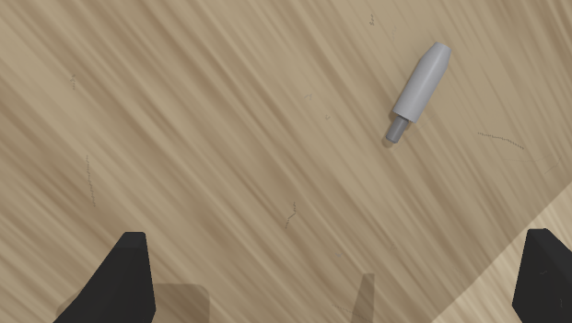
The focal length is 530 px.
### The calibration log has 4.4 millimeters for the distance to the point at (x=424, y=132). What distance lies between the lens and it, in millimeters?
That 4.4 millimeters doesn't fit this picture. I'd estimate 221 millimeters.

